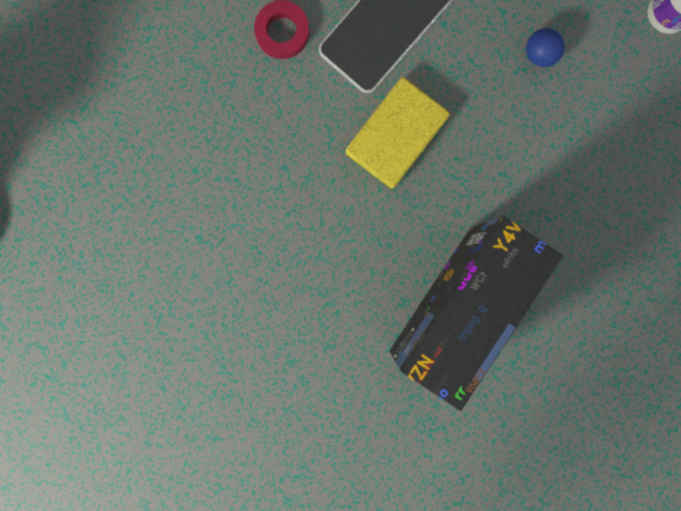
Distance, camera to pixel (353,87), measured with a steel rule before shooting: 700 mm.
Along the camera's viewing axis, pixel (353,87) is 700 mm out.
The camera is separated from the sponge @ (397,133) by 679 mm.
